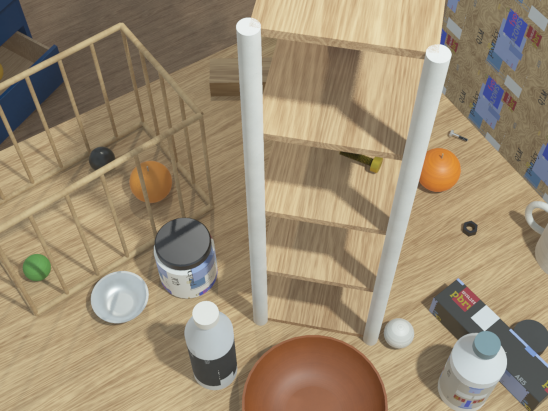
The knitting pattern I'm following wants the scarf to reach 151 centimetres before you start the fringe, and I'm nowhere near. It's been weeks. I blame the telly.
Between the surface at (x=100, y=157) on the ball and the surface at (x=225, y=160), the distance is 19 centimetres.
